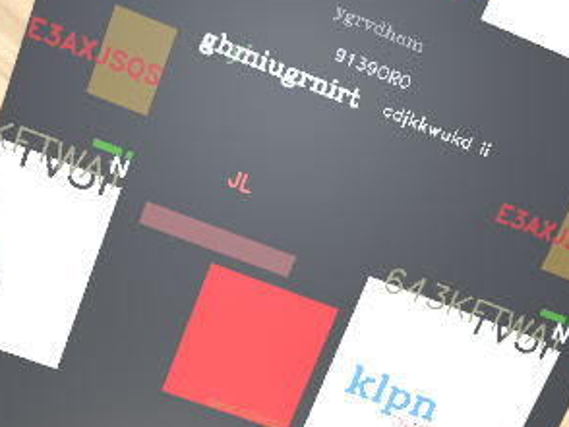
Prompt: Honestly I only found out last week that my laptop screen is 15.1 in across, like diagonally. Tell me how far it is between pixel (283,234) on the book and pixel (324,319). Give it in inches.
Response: 0.9

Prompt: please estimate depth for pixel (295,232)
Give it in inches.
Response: 7.6

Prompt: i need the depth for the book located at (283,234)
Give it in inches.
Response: 7.6

